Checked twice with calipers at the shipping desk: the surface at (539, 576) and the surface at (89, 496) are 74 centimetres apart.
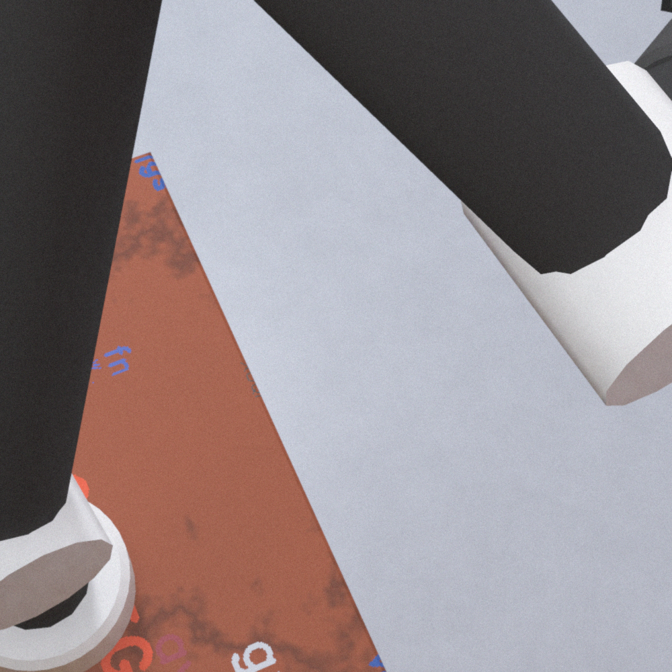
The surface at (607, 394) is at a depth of 31.4 centimetres.
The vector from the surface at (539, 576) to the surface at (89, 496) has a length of 74 centimetres.
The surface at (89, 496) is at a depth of 58 centimetres.
